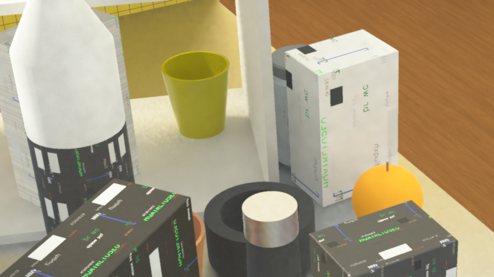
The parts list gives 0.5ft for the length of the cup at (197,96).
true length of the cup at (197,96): 0.5ft
